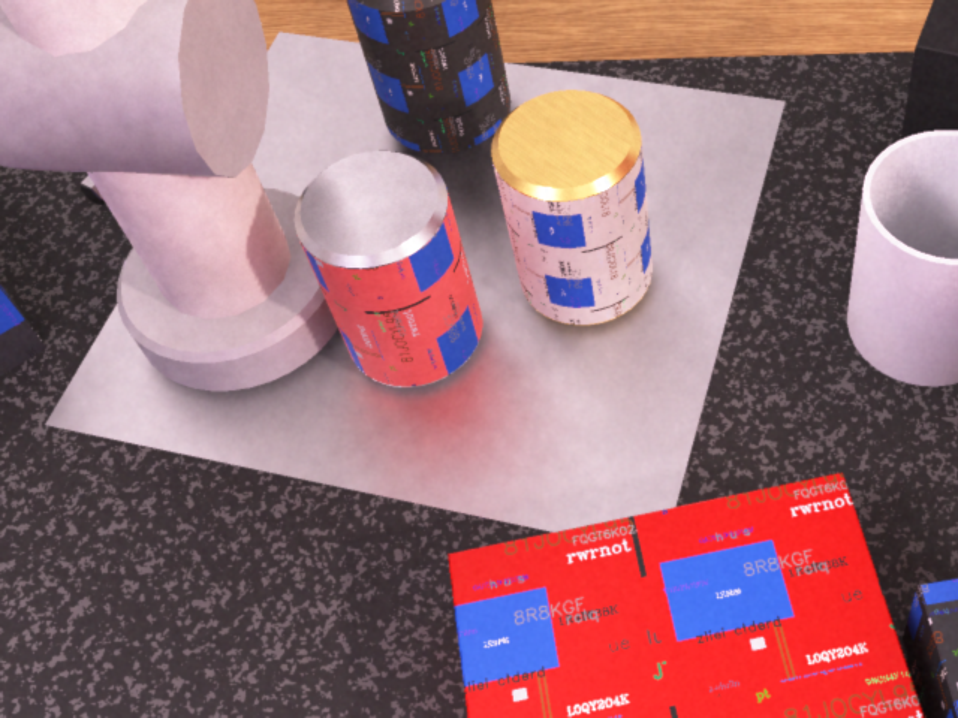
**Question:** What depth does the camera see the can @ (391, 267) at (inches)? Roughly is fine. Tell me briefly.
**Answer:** The can @ (391, 267) sits about 23 inches away.

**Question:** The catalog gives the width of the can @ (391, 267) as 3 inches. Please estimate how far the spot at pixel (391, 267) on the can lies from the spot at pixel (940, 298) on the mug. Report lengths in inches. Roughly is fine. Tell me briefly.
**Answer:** I get 11 inches.

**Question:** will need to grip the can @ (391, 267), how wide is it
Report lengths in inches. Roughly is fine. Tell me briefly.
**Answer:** The answer is 3 inches.

